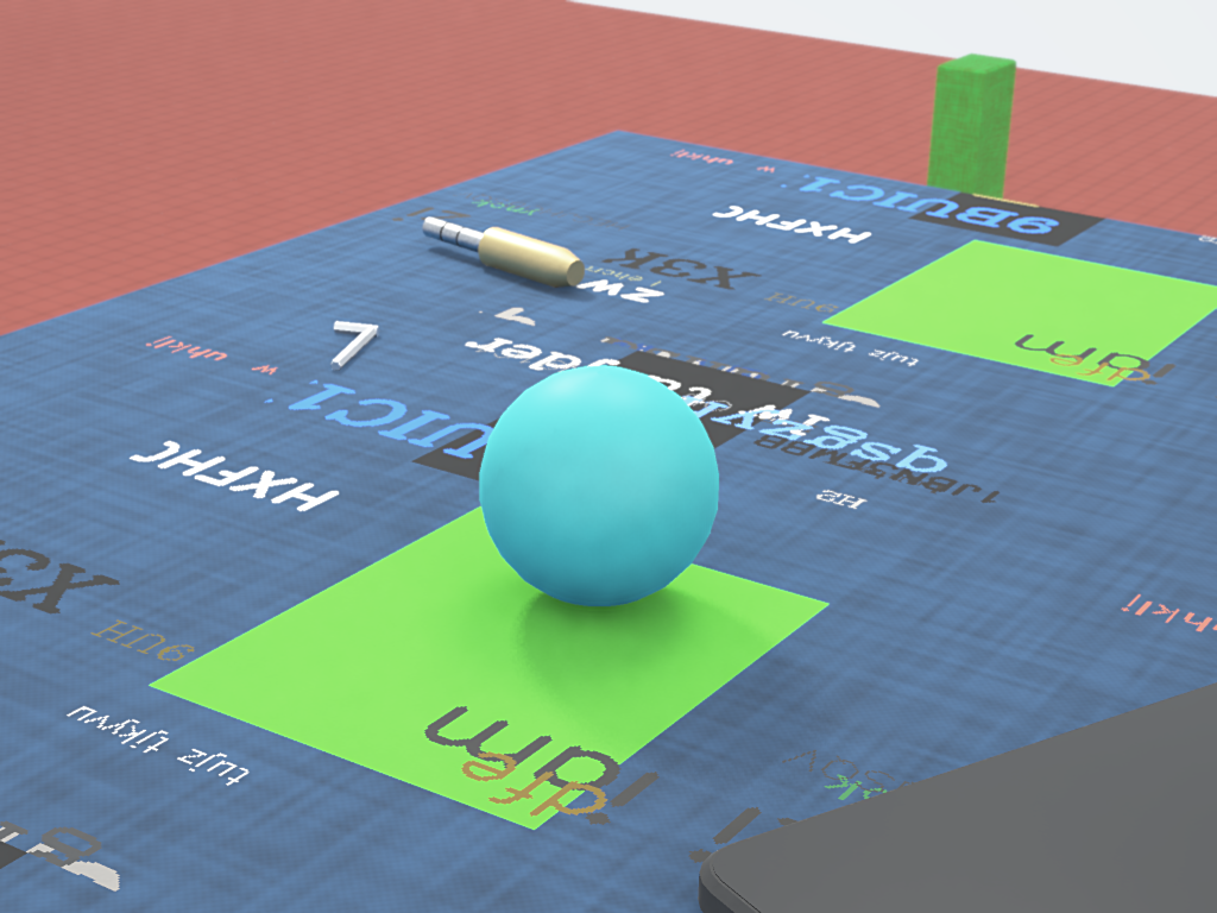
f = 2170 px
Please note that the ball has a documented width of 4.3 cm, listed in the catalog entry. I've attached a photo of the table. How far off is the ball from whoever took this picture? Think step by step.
Real size ≈ 4.3 cm, as given
Endpoints: (479, 486), (718, 486)
Apparent size = 718 - 479 = 239 px
Depth = focal length × real size / apparent size = 2170 × 4.3 / 239 = 39.0 cm
